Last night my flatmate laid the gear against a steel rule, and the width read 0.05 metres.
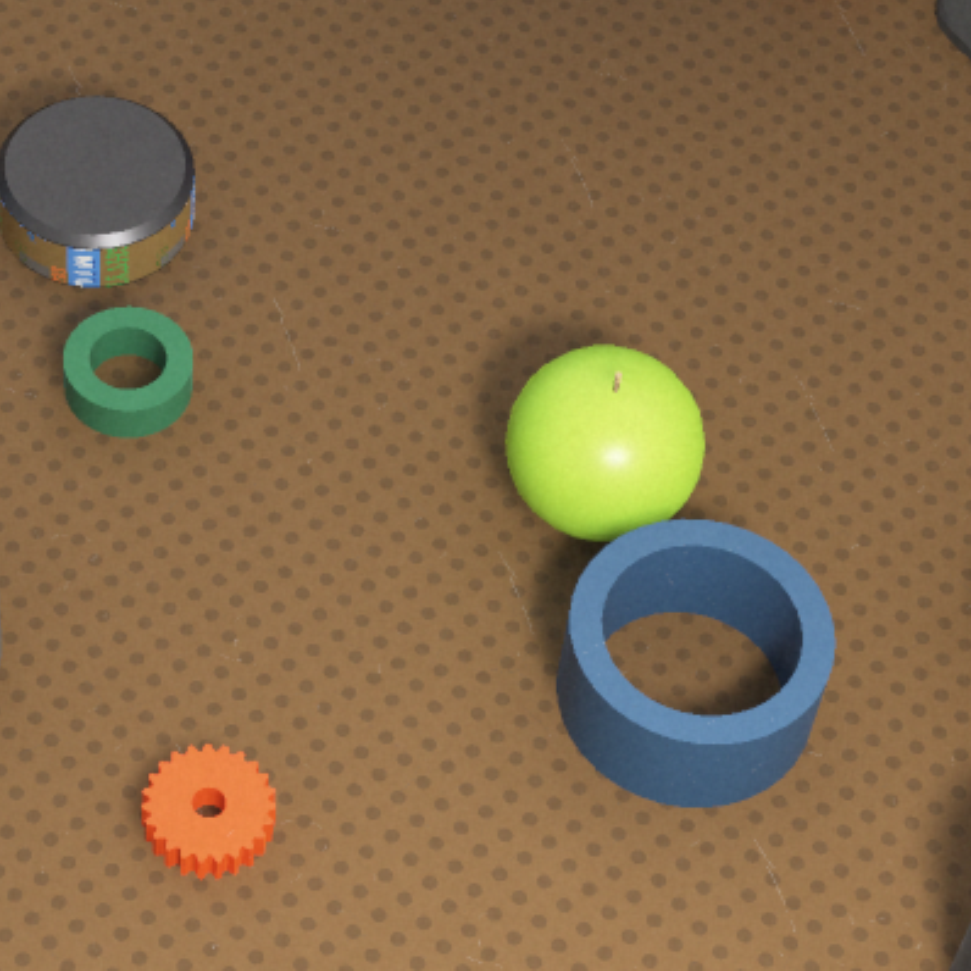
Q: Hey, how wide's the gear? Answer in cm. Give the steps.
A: True size = 5.0 cm (as stated)
So the width is 5.0 cm.
